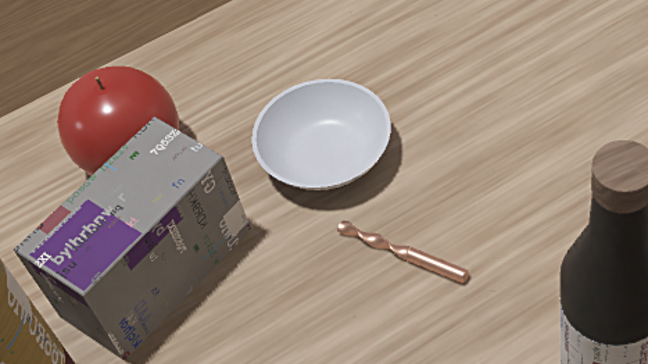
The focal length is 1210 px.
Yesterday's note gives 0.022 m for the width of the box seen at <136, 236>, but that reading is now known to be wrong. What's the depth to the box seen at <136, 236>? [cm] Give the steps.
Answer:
True span ~ 9.7 cm
Edge pixels: (86, 181), (193, 288)
Apparent span = sqrt((193 - 86)**2 + (288 - 181)**2) = 151 px
Depth = focal length * true span / apparent span = 1210 * 9.7 / 151 = 77.7 cm
